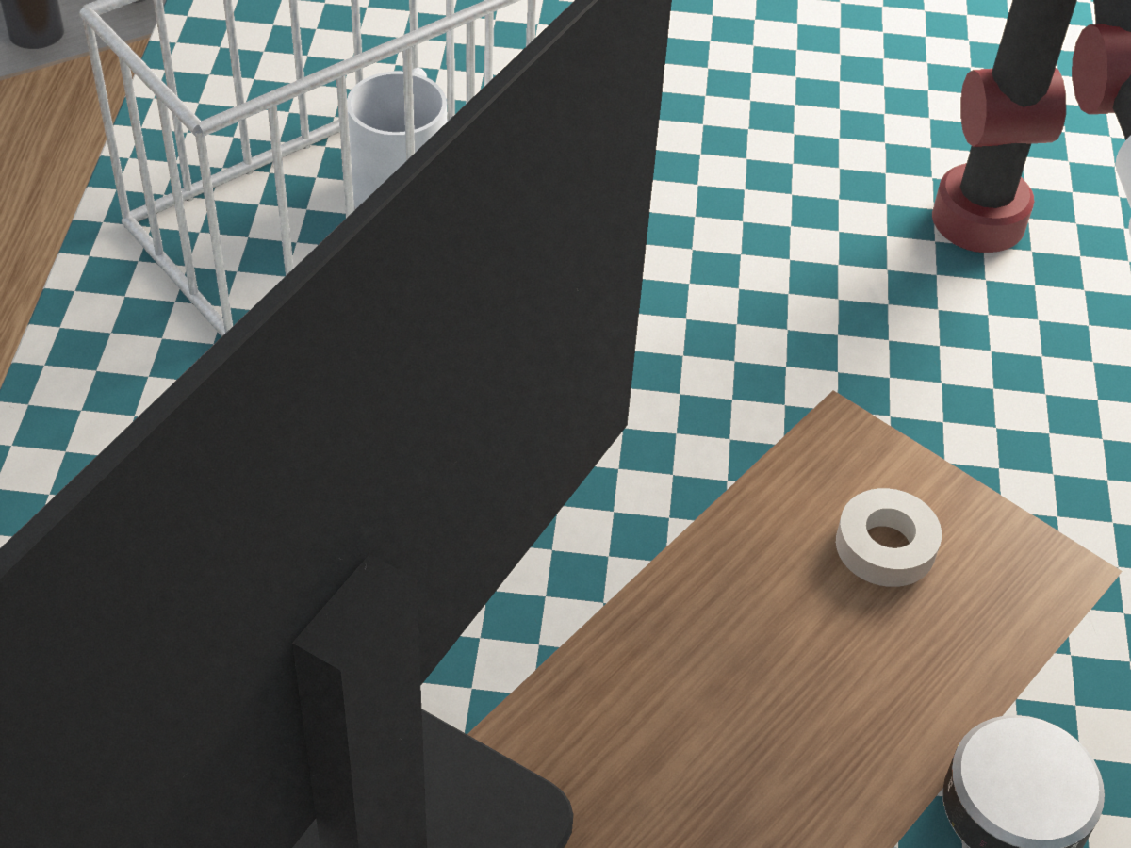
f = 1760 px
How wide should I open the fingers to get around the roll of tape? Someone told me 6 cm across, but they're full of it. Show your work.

Distance from the camera ≈ 111.4 cm
Edges: (839, 524), (937, 550)
Size in the image = √((937 − 839)² + (550 − 524)²) = 101 px
Physical size = distance from the camera × size in the image / focal length = 111.4 × 101 / 1760 = 6.4 cm
